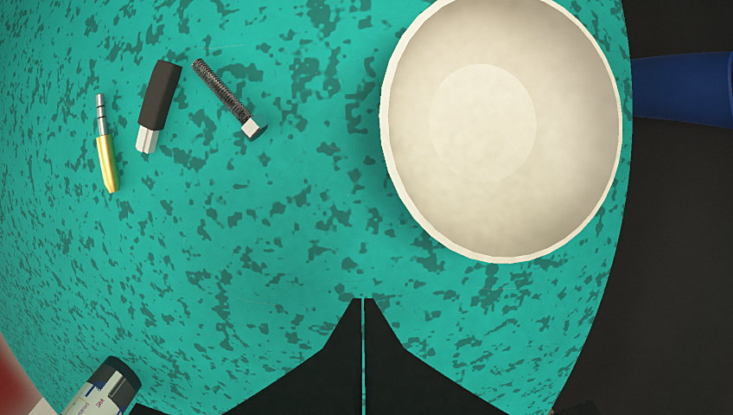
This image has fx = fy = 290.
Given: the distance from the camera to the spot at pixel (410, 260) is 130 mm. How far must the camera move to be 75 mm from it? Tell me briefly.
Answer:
That comes to 55 mm.
